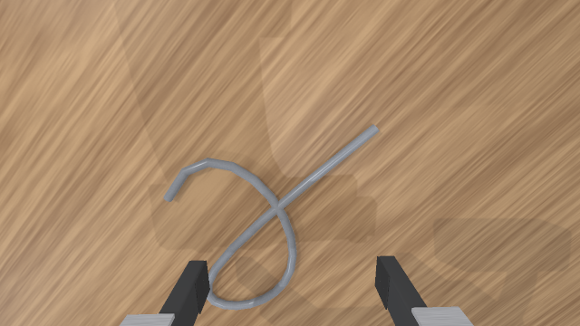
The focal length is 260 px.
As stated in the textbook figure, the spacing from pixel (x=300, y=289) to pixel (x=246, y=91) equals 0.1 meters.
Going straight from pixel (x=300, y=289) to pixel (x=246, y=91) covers 0.1 meters.
